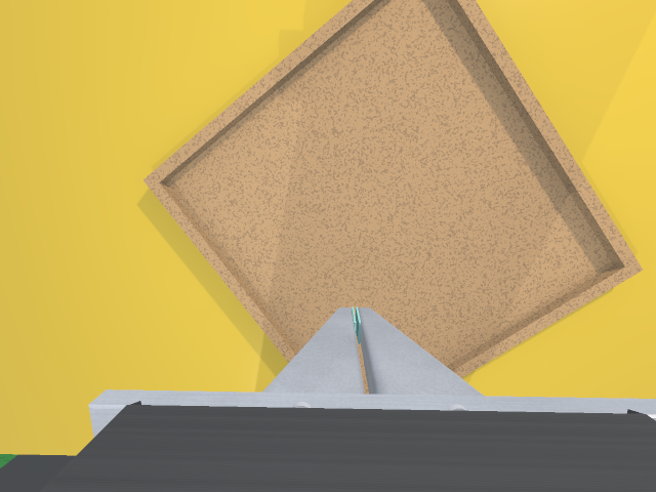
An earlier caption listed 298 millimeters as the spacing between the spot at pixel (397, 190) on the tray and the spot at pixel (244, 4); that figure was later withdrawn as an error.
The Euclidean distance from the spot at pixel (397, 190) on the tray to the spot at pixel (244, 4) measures 145 millimeters.
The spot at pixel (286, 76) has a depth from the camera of 169 millimeters.
